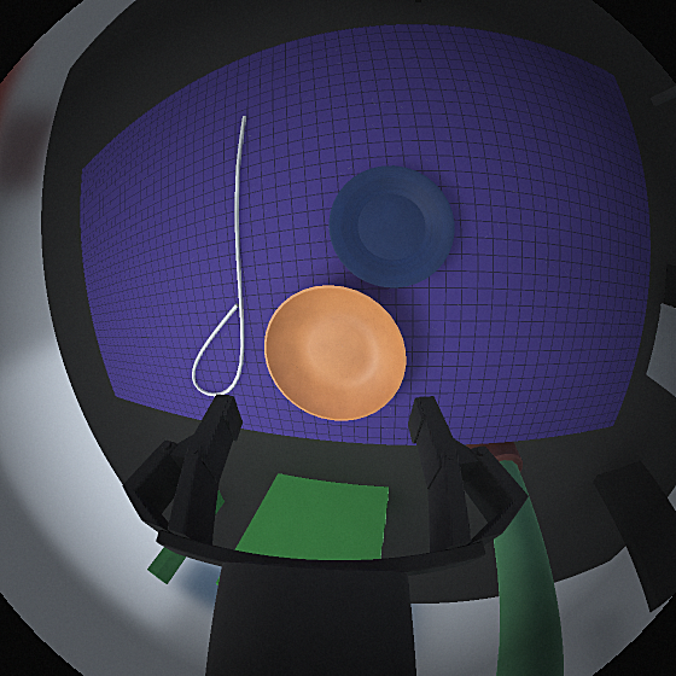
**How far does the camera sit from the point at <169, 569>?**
About 120.7 cm.

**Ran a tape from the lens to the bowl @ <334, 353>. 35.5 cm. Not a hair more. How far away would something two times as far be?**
71 cm.

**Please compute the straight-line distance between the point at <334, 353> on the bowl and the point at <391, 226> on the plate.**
About 18 cm.

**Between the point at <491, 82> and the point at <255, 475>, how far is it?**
About 233.3 cm.

